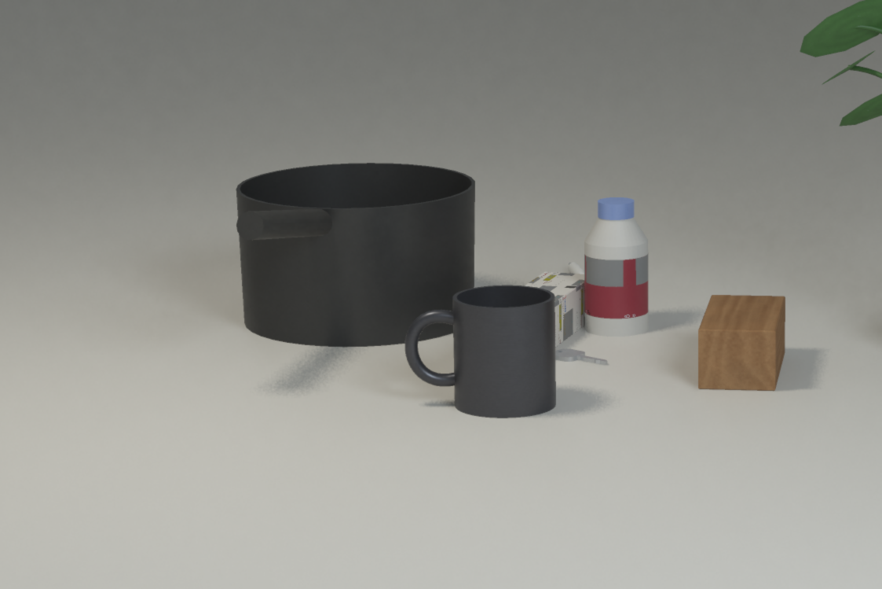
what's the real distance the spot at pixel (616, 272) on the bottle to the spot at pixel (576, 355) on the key 0.1 m.
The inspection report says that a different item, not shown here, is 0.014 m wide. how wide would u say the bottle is 0.05 m.
